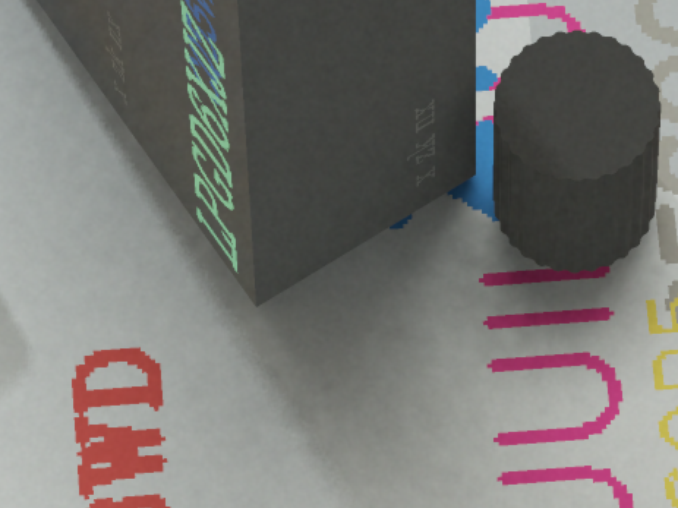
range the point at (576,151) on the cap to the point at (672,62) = 4.4 cm
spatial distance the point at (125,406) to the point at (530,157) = 6.8 cm
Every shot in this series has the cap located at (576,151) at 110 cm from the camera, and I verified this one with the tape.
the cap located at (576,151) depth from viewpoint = 110 cm
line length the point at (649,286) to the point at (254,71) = 9.6 cm
